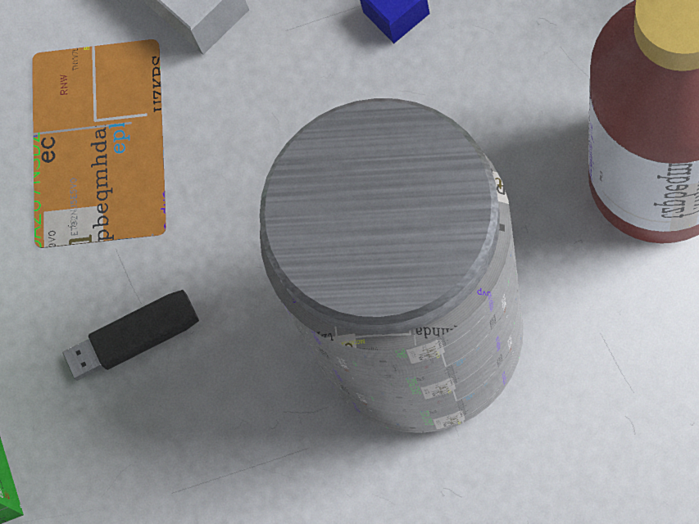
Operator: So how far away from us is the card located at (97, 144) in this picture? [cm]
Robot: 69.6
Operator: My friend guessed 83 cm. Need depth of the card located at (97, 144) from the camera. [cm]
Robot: 69.6
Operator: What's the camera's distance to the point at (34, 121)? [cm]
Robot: 70.2
